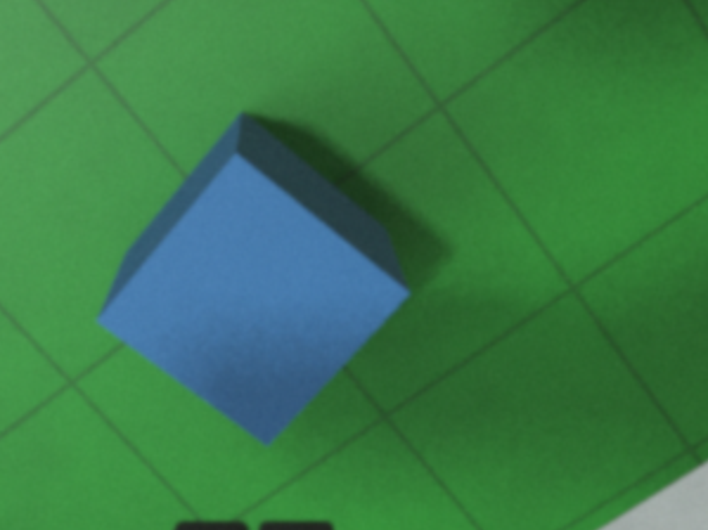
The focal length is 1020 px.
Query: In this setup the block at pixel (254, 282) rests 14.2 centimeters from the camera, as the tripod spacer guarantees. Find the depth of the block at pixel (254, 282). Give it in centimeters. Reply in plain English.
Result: The answer is 14.2 centimeters.
